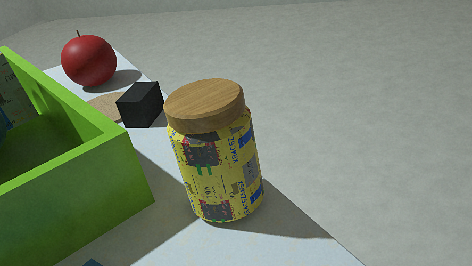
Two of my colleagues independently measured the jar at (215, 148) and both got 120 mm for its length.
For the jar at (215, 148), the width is 64 mm.
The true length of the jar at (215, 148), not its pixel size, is 120 mm.
